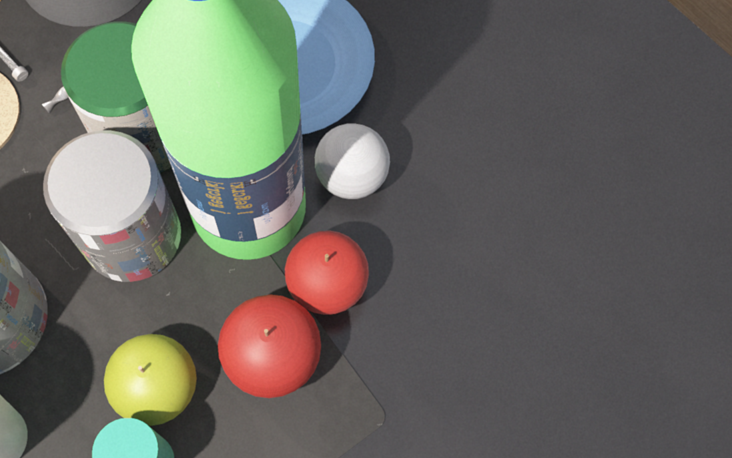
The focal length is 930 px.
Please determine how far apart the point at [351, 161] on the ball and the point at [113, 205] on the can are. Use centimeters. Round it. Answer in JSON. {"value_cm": 17}
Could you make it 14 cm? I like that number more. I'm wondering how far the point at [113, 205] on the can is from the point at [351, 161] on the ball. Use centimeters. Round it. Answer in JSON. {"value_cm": 17}
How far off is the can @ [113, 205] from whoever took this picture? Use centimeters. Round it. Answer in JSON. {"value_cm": 59}
